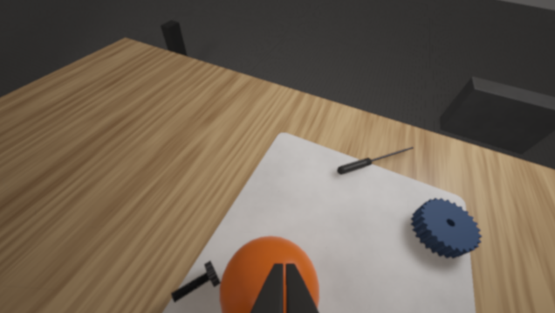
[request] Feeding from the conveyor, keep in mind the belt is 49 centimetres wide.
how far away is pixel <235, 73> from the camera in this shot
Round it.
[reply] Along the camera's viewing axis, pixel <235, 73> is 39 centimetres out.
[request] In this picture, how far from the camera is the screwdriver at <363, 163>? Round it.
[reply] The depth of the screwdriver at <363, 163> is 26 centimetres.
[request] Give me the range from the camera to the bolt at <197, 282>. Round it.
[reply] The range from the camera to the bolt at <197, 282> is 17 centimetres.
